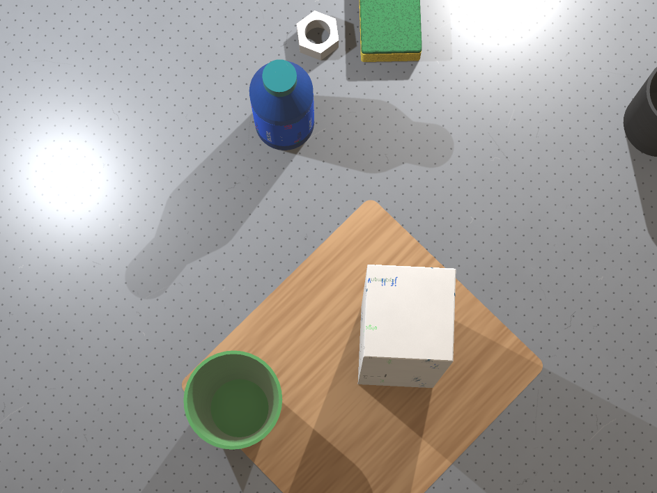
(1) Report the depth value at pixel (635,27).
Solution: approx. 128.9cm
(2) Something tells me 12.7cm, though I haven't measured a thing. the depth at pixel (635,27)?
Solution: approx. 128.9cm
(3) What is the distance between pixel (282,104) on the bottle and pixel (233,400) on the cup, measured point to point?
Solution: approx. 27.7cm
